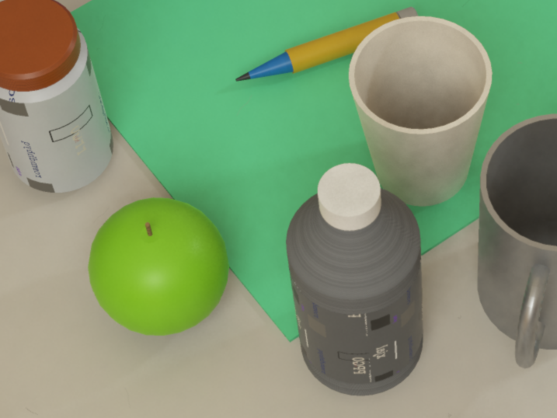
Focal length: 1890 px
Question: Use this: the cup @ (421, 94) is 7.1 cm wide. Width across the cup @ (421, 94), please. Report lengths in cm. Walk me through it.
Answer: True size = 7.1 cm (from the question)
So the width is 7.1 cm.
